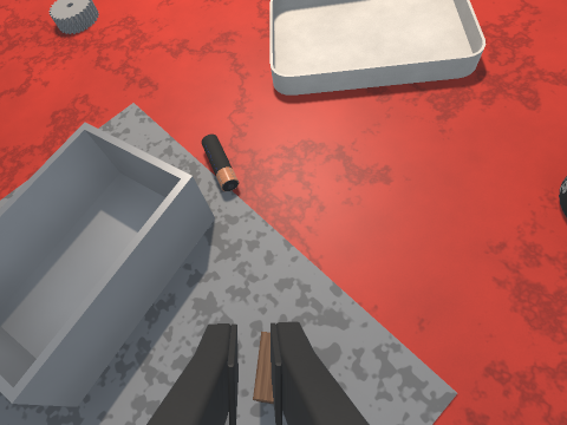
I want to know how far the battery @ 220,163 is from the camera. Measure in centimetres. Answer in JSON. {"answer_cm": 29.1}
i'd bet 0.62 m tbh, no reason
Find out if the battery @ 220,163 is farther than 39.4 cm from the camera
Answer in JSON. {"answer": false}
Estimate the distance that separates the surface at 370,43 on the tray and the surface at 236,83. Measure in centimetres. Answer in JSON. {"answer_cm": 12.6}
